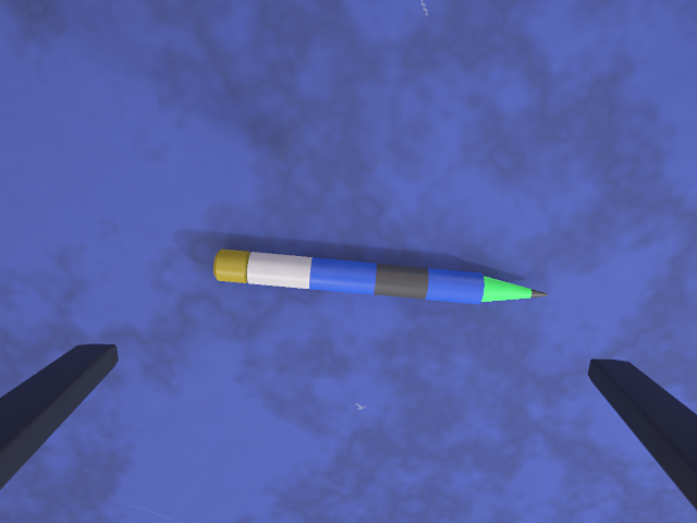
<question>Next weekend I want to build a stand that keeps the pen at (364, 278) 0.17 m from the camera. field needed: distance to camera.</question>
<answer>0.14 m.</answer>
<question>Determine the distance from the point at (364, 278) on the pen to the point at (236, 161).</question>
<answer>0.05 m.</answer>
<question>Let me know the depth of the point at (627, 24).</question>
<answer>0.125 m.</answer>
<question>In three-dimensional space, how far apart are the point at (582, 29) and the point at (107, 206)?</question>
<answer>0.142 m.</answer>
